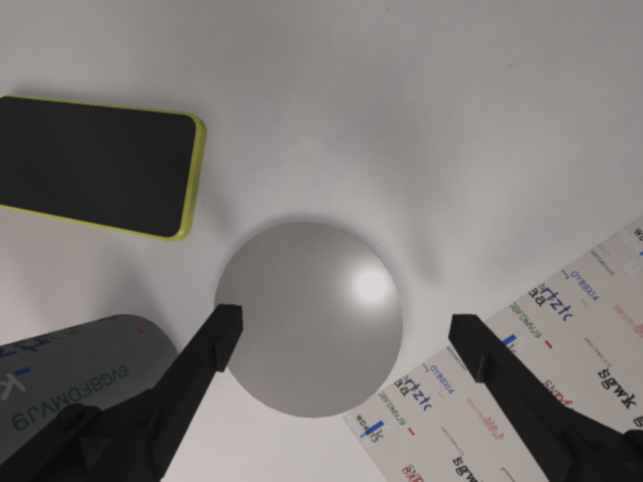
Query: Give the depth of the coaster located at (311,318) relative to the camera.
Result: It's 0.145 m away.
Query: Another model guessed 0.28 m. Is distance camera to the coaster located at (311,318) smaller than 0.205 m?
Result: Yes.
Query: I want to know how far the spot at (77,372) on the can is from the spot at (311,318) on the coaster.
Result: It's about 0.095 m.
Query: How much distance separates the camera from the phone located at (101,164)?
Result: 0.165 m, roughly.
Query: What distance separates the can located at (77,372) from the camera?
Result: Depth: 0.114 m.
